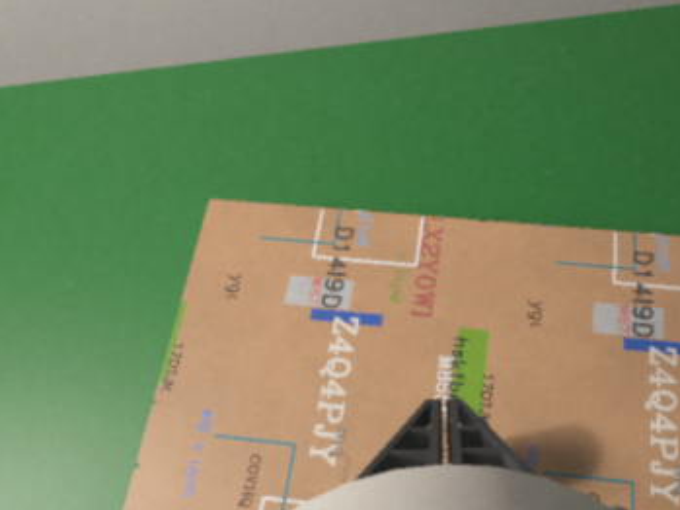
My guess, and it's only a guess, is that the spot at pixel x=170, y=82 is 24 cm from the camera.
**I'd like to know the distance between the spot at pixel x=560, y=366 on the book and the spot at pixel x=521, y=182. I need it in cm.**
They're about 9.7 centimetres apart.

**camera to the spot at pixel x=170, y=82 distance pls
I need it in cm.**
Its depth is about 32.4 centimetres.

